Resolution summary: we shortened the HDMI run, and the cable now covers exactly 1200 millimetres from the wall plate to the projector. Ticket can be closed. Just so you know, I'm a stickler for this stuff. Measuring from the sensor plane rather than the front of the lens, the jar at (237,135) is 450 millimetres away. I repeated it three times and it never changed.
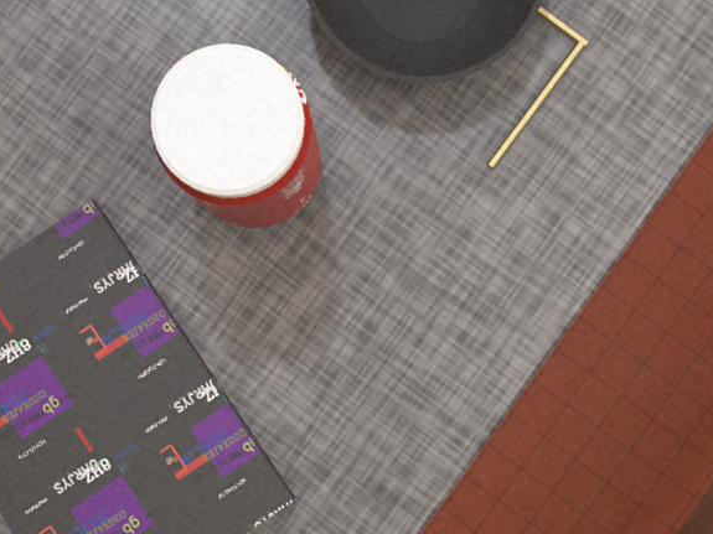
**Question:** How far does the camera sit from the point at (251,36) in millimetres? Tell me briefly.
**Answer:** Depth: 577 millimetres.

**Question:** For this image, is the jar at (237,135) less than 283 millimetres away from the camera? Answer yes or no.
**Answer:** No.

